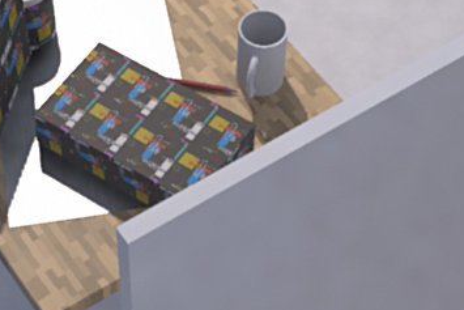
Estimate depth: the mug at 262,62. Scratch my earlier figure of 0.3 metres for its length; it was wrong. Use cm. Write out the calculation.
Real span ≈ 12.3 cm
Endpoints: (259, 96), (264, 9)
Span in the image = √((264 - 259)² + (96 - 9)²) = 87 px
Focal length ≈ 1370 px
Distance from the camera = focal length × real span / span in the image = 1370 × 12.3 / 87 = 193.7 cm
